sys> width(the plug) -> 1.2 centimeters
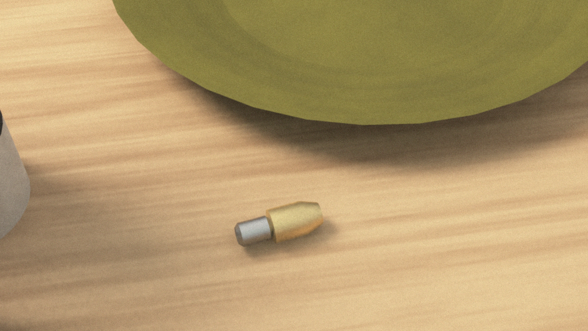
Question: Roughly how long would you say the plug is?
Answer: 3.1 centimeters

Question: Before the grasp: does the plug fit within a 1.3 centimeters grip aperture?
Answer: yep

